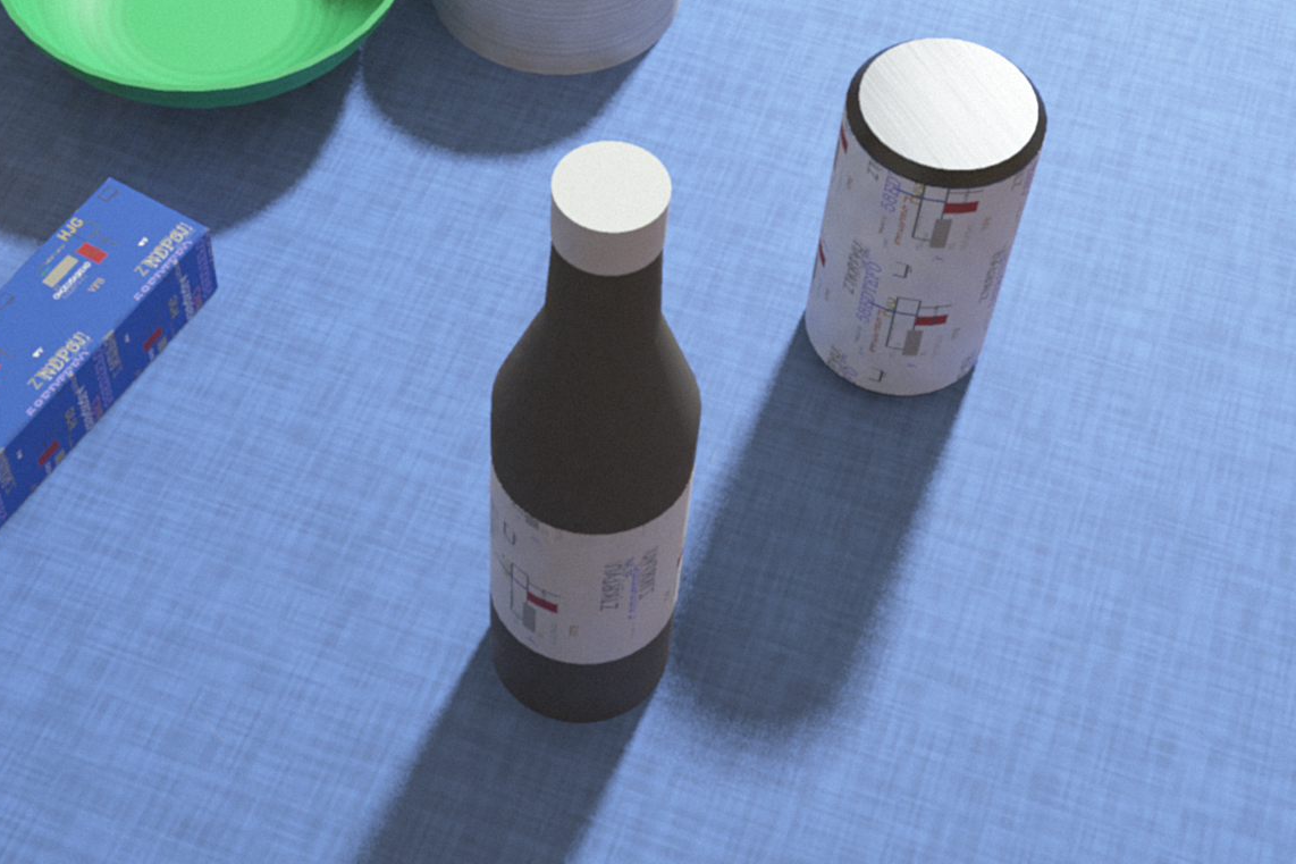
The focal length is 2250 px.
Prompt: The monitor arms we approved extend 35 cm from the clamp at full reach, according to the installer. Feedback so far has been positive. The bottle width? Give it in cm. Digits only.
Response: 5.8

